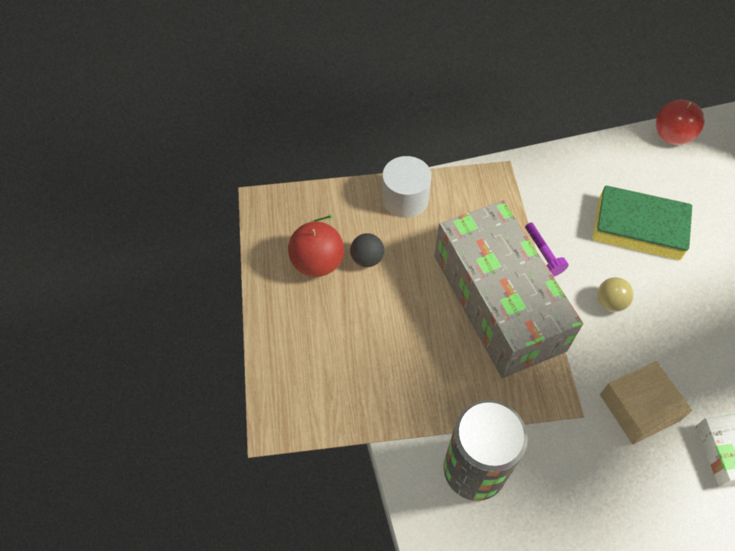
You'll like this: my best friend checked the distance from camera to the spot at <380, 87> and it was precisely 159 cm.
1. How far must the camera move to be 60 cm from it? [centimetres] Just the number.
99
